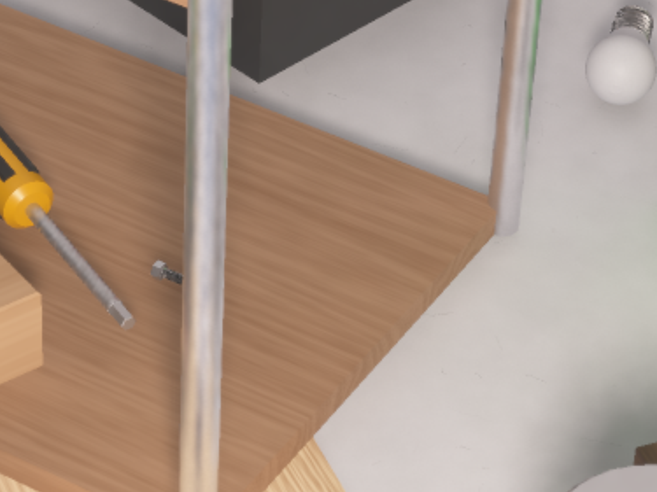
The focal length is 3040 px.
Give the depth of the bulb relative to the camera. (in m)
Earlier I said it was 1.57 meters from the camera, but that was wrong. 1.22 meters.
